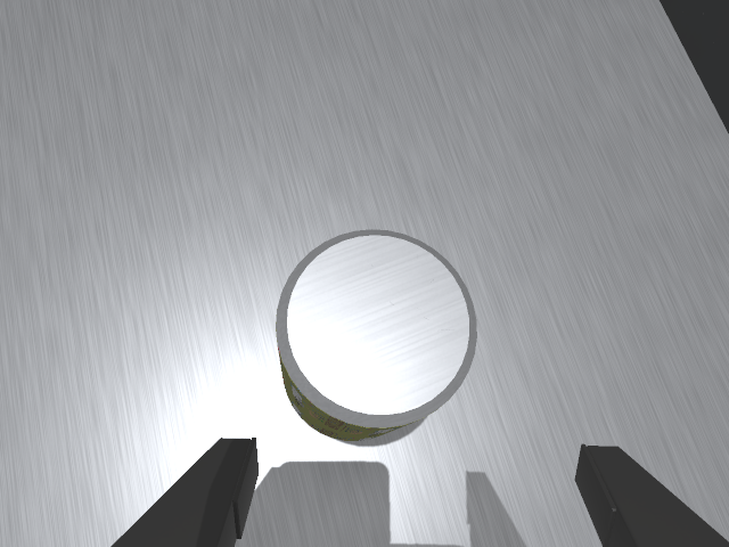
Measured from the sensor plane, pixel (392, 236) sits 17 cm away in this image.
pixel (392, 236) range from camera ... 17 cm
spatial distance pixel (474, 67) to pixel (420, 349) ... 19 cm
